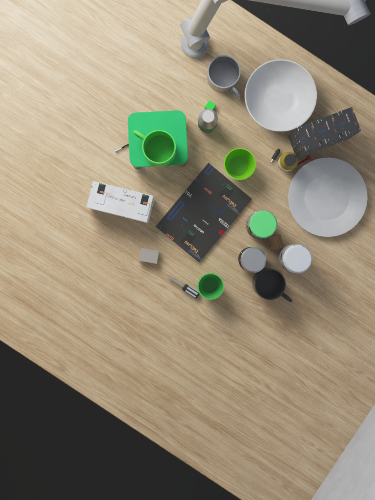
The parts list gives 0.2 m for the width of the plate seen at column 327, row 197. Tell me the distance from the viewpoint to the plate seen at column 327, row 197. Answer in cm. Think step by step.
Real size = 20.0 cm (as stated)
Edge pixels: (288, 197), (367, 197)
Size in pixels = 367 - 288 = 79 px
Focal length ≈ 990 px
Distance from the camera = focal length * real size / size in pixels = 990 * 20.0 / 79 = 250.6 cm
